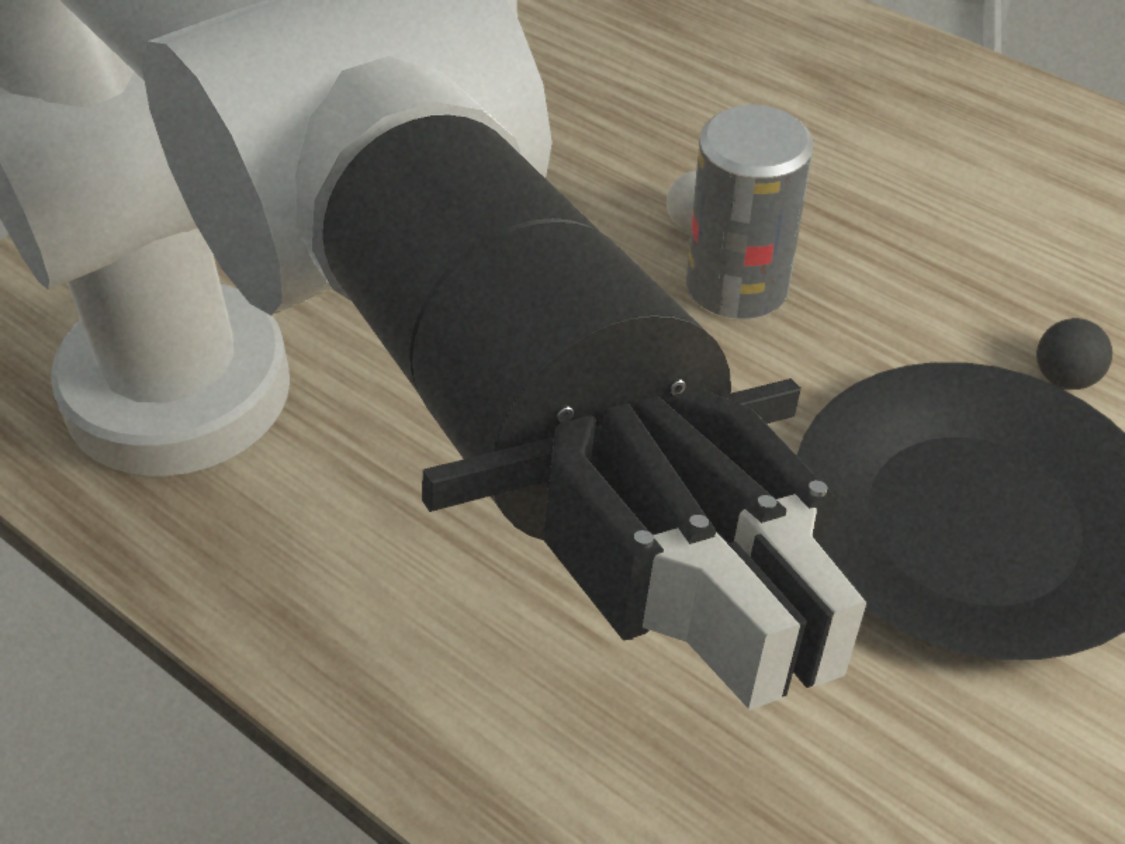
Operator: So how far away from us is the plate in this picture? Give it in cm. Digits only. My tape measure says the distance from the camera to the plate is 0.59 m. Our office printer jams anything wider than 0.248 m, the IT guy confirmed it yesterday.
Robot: 59
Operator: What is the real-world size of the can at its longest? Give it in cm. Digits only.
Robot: 9.8
